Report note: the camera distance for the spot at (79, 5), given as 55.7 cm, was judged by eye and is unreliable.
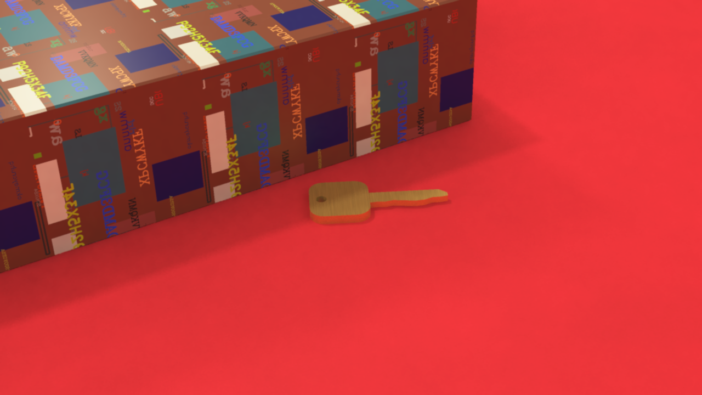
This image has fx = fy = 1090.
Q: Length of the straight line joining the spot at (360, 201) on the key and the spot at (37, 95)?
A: 12 cm
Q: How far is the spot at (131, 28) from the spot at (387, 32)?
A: 9.5 cm
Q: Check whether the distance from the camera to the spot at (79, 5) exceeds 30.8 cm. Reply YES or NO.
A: YES
